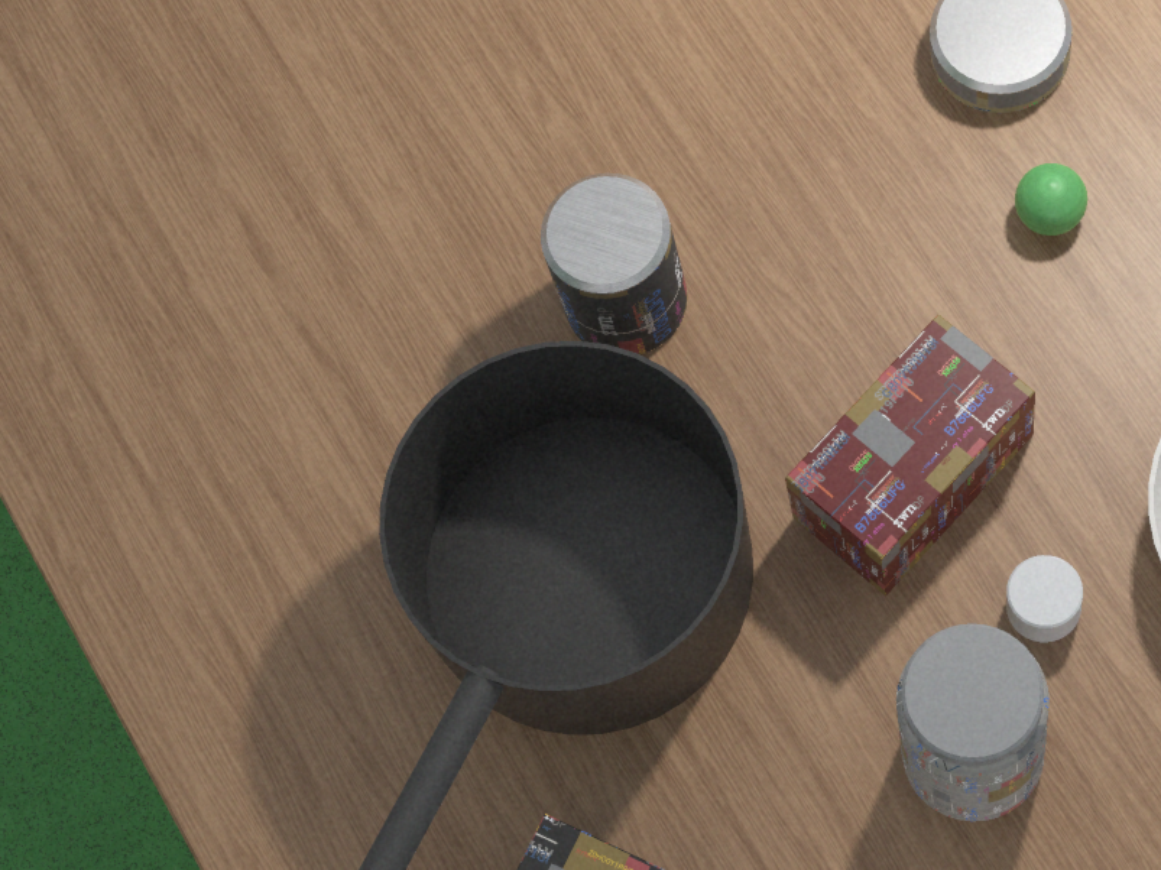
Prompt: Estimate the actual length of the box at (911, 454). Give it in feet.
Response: 0.5

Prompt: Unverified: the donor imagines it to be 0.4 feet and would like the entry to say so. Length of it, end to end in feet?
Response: 0.5

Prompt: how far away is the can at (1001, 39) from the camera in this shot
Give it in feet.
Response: 5.7

